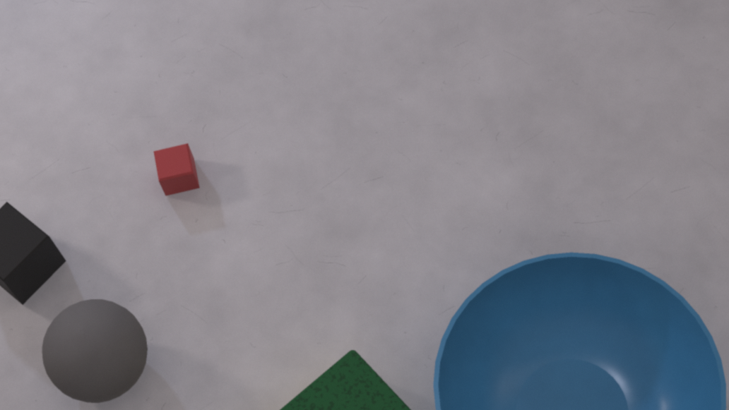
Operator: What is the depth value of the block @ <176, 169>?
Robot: 90 centimetres.
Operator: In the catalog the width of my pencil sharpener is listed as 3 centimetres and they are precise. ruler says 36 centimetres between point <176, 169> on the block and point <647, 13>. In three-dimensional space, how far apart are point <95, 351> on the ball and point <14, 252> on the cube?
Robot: 10 centimetres.
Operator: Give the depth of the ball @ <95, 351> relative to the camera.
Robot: 80 centimetres.
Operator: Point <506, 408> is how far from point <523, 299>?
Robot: 7 centimetres.
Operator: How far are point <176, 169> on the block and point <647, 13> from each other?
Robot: 36 centimetres.
